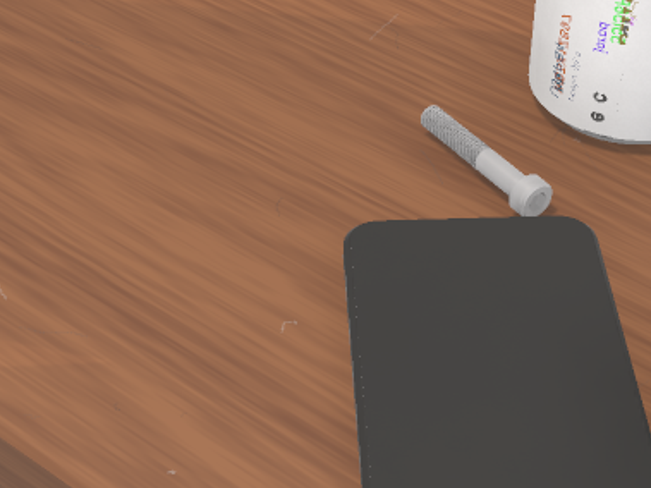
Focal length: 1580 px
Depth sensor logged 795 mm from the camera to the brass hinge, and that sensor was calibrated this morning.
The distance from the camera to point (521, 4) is 563 mm.
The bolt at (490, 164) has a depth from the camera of 476 mm.
